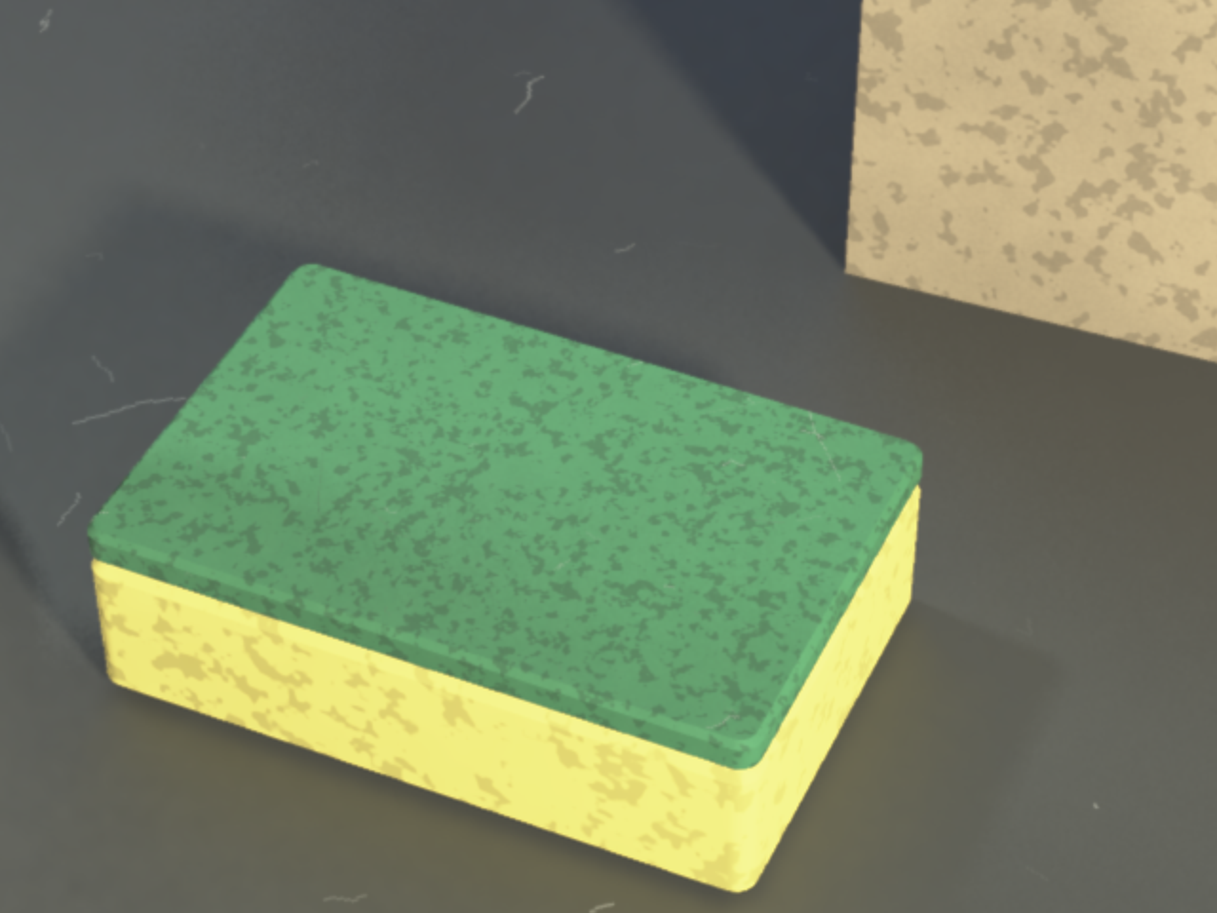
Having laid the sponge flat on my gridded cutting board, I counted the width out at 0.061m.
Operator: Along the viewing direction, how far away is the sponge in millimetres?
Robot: 403 millimeters
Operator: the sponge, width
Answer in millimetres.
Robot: 61 millimeters
